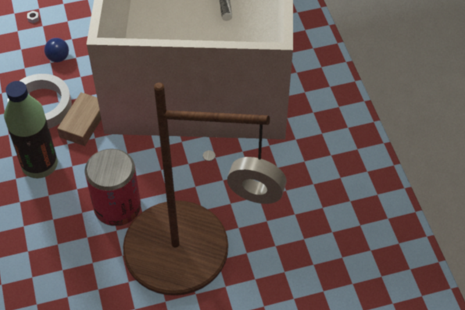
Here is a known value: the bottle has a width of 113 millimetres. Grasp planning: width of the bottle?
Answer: 113 millimetres
